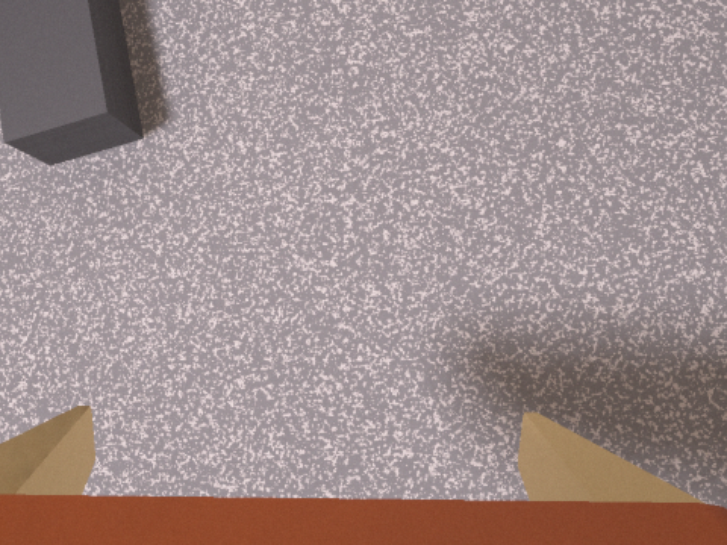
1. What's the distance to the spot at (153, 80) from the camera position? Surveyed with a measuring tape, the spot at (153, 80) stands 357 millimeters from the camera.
357 millimeters
